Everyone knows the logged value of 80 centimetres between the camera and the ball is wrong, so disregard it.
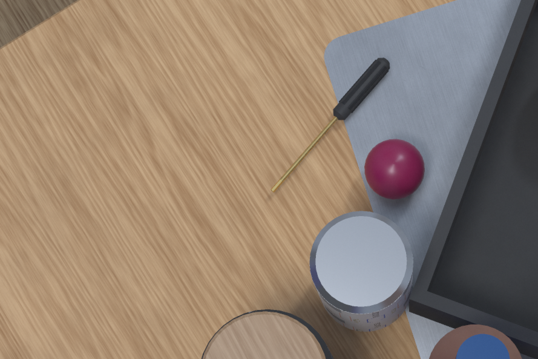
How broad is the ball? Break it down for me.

Depth ≈ 110.0 cm
Endpoints: (364, 169), (424, 169)
Size in the image = 424 - 364 = 60 px
Focal length ≈ 1570 px
Actual size = depth * size in the image / focal length = 110.0 * 60 / 1570 = 4.2 cm
